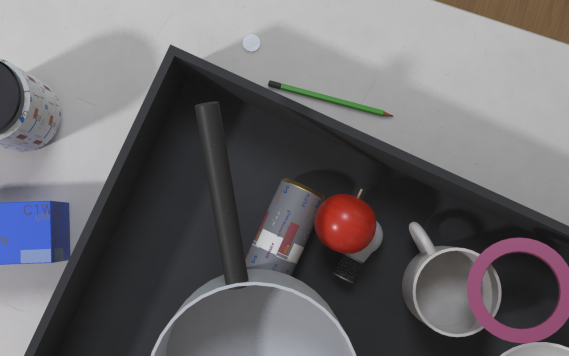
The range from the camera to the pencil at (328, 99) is 96.8 centimeters.
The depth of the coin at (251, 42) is 97.6 centimeters.
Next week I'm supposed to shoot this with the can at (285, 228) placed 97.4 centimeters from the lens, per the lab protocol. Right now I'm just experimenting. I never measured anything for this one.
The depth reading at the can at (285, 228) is 91.1 centimeters.
